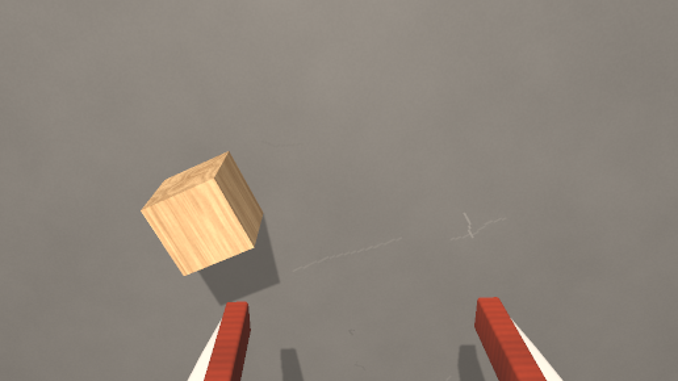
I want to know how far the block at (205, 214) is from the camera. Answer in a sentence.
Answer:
The block at (205, 214) sits about 149 millimeters away.
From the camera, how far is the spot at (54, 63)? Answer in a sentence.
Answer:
The camera is 156 millimeters from the spot at (54, 63).
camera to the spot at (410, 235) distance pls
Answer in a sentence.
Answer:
It's 181 millimeters away.
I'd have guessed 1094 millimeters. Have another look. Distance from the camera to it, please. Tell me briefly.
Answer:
Around 181 millimeters.
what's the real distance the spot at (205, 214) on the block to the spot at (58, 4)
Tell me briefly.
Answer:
Roughly 76 millimeters.
